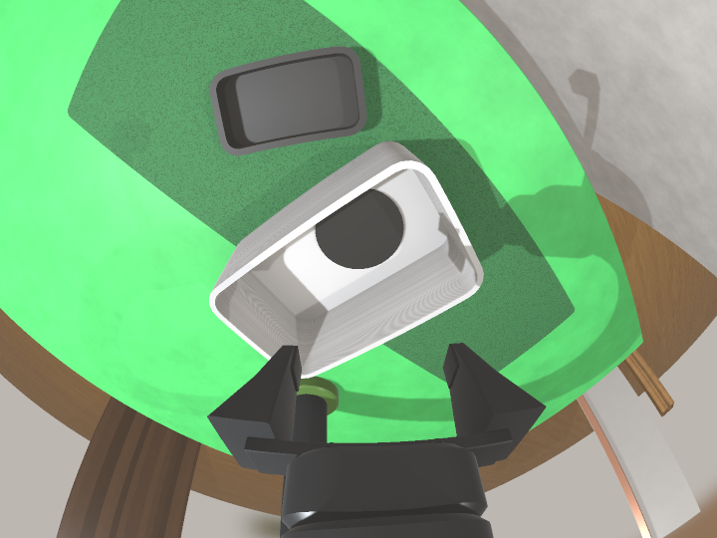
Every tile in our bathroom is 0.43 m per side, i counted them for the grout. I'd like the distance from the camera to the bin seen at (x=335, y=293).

~0.34 m

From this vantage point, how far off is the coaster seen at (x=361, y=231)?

~0.298 m

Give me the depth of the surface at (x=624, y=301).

~0.396 m

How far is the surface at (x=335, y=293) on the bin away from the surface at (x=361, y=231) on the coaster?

~0.081 m

